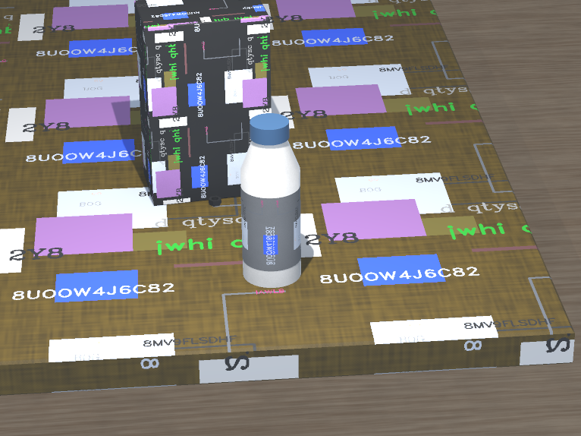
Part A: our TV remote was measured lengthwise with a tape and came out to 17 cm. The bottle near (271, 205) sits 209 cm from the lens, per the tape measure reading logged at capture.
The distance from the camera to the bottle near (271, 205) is 209 cm.
